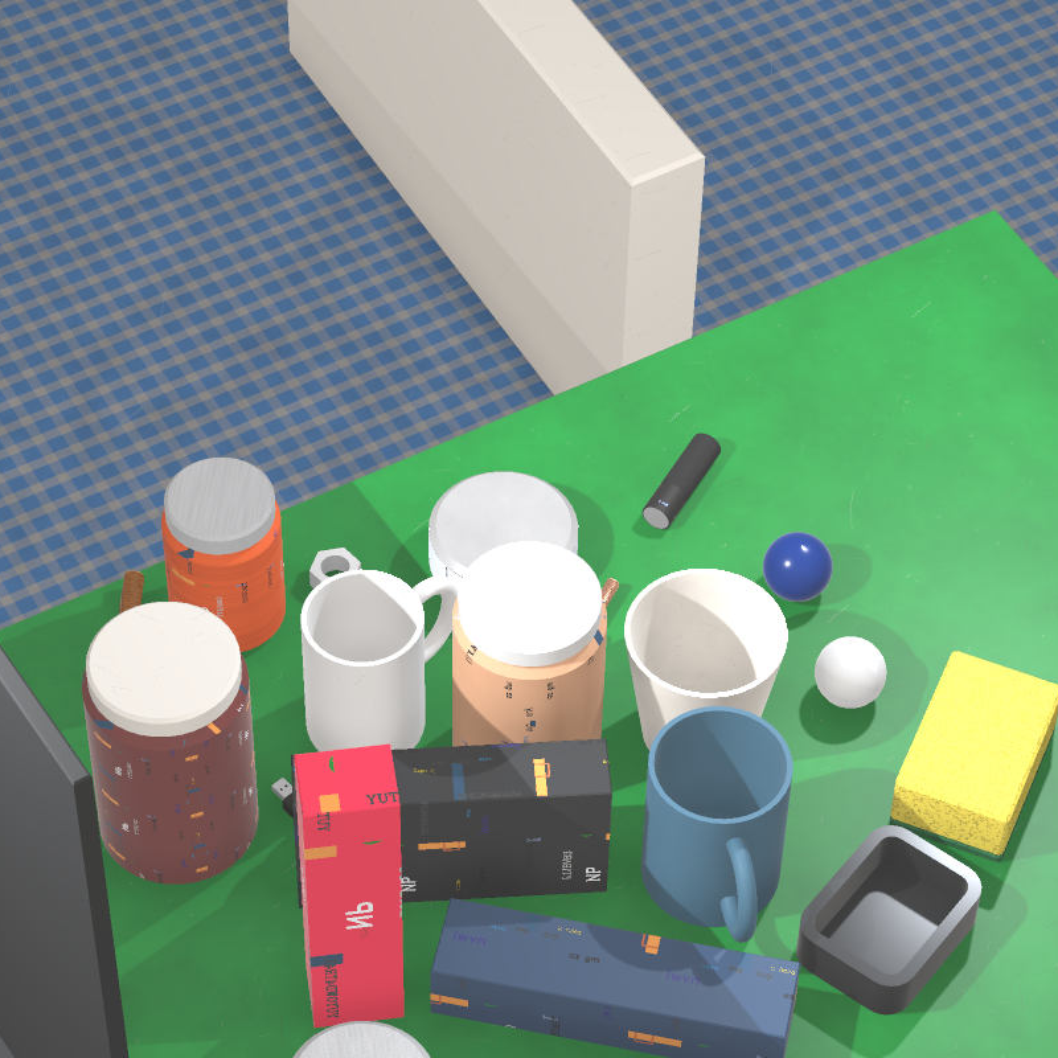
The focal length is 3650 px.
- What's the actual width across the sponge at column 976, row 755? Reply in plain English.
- Approximately 0.2 feet.
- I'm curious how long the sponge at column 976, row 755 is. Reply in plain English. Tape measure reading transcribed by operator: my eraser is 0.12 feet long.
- I'd put the sponge at column 976, row 755 at 0.3 feet.
